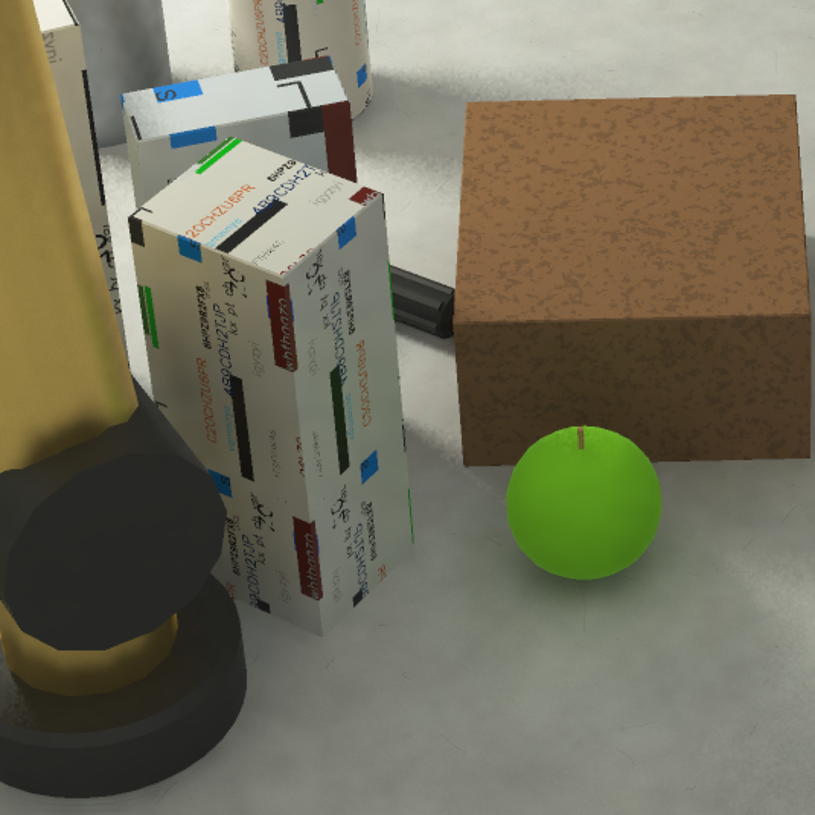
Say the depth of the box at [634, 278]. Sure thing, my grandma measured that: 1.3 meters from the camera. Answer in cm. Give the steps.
Depth ≈ 130.0 cm (as stated)
So the depth is 130.0 cm.
